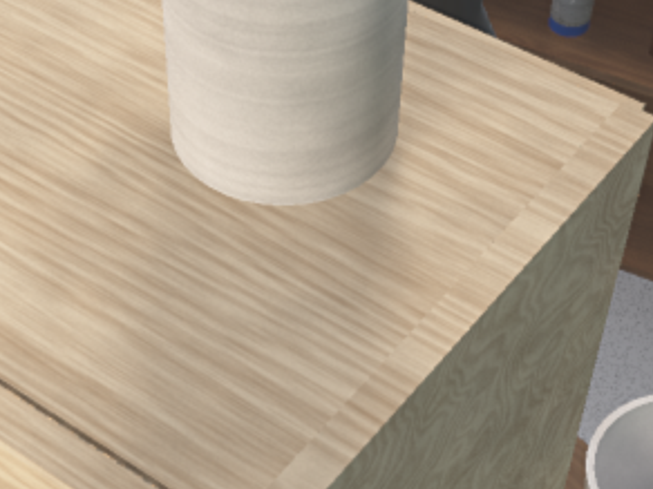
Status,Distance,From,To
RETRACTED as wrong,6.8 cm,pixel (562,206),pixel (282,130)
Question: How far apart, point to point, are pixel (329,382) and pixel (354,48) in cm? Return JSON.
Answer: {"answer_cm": 8.4}

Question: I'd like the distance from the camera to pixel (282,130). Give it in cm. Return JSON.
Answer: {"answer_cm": 41.1}

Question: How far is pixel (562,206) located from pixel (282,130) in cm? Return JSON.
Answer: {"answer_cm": 8.1}

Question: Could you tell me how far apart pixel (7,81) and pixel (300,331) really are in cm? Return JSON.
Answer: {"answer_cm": 13}

